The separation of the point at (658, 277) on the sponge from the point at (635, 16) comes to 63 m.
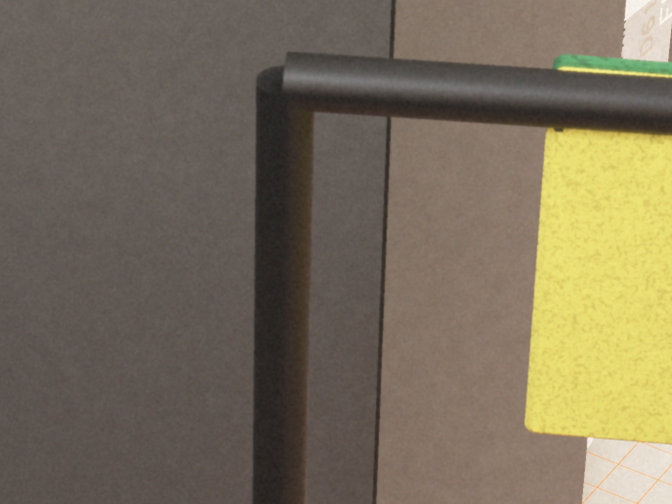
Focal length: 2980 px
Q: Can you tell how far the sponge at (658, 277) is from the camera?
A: 77.6 centimeters
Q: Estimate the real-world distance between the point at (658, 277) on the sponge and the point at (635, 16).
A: That 63 m doesn't fit this picture. I'd estimate 62.9 centimeters.
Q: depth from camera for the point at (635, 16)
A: 139.1 centimeters
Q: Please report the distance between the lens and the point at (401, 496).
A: 105.3 centimeters
